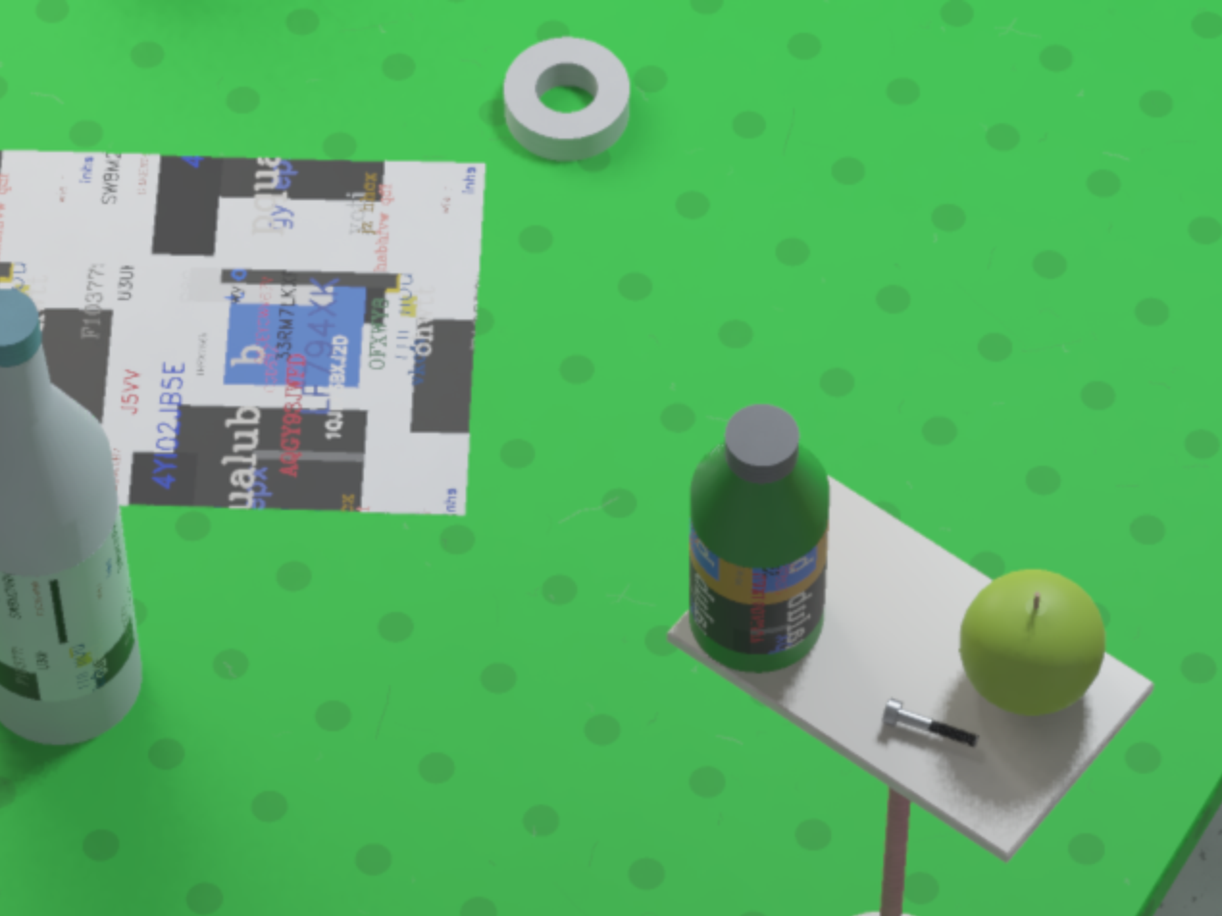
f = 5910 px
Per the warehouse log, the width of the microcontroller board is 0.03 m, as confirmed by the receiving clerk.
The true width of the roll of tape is 0.06 m.
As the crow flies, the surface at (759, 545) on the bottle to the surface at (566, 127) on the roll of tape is 0.62 m.
